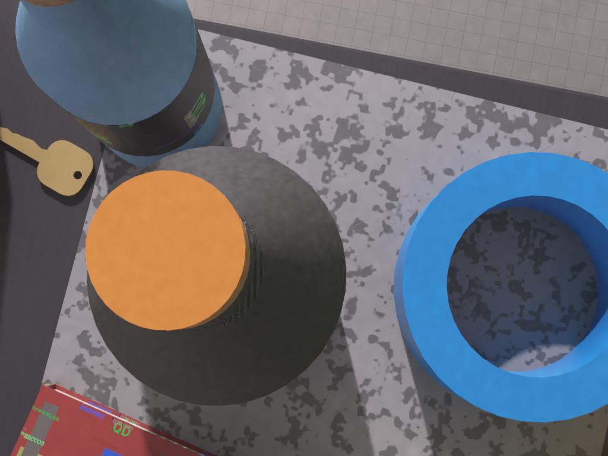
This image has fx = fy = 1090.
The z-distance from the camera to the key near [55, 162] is 506 mm.
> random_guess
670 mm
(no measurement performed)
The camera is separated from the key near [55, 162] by 506 mm.
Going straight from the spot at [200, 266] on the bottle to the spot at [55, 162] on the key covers 320 mm.
